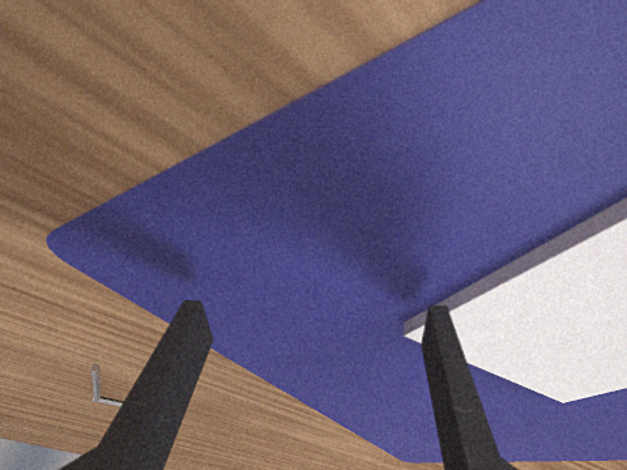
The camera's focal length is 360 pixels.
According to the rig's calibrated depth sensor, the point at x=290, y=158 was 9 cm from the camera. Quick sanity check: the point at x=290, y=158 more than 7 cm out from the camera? Yes
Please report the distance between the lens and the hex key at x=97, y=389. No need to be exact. 25 cm
